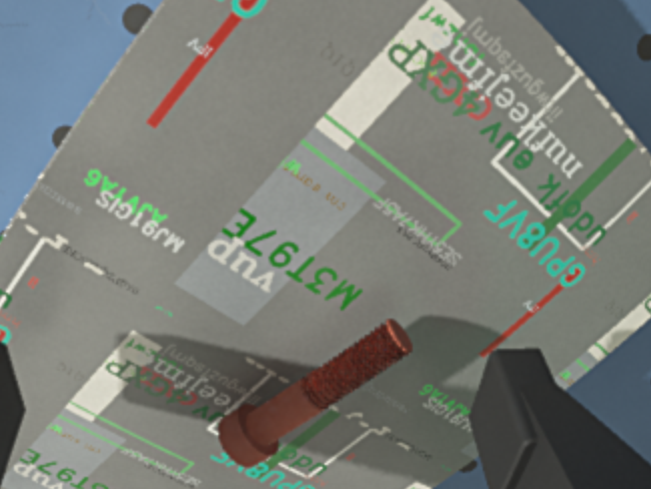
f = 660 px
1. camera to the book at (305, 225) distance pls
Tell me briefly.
11.5 cm.
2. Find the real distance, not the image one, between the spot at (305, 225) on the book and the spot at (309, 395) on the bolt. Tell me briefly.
~3.4 cm
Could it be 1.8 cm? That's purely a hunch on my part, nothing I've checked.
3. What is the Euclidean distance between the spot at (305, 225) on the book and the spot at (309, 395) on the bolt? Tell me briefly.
Estimated: 3.4 cm.
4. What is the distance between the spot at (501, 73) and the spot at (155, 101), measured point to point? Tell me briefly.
5.6 cm
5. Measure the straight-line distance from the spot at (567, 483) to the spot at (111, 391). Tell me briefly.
About 9.1 cm apart.
